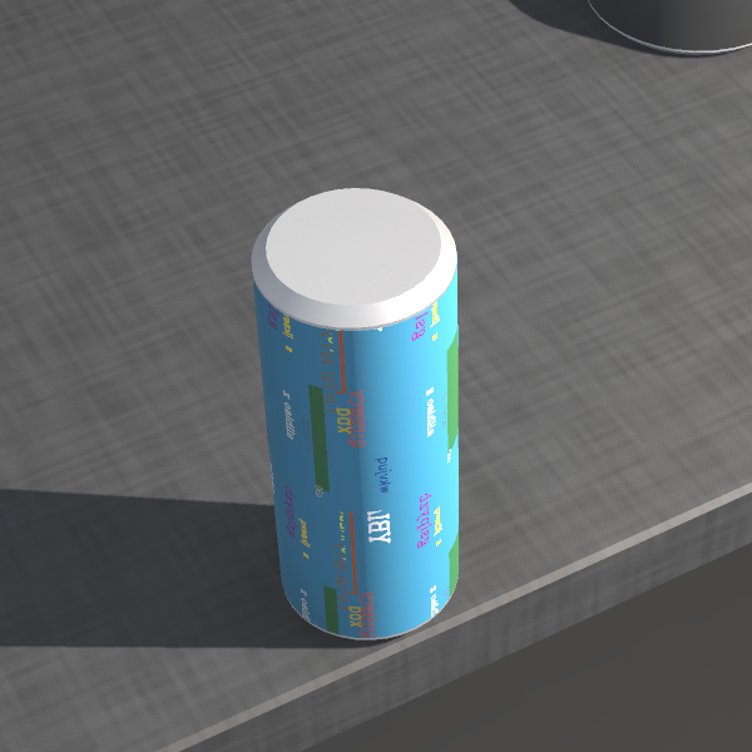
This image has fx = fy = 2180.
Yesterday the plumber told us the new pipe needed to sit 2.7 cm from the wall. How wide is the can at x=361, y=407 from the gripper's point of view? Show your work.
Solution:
Depth ≈ 58.7 cm
Endpoints: (266, 415), (458, 413)
Size in pixels = √((458 - 266)² + (415 - 413)²) = 192 px
Physical size = depth · size in pixels / focal length = 58.7 · 192 / 2180 = 5.2 cm
